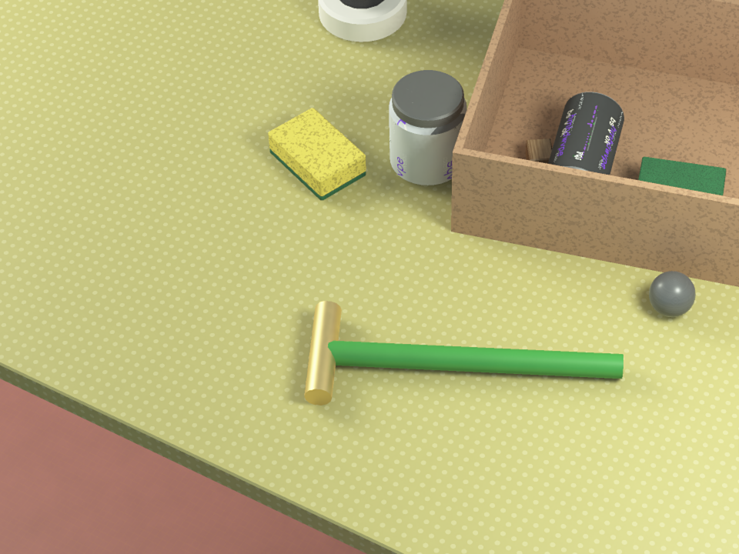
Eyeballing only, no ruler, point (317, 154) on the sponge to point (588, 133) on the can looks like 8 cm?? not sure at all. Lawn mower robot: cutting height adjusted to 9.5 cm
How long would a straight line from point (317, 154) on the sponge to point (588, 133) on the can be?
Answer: Roughly 29 cm.
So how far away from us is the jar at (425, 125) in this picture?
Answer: Roughly 189 cm.
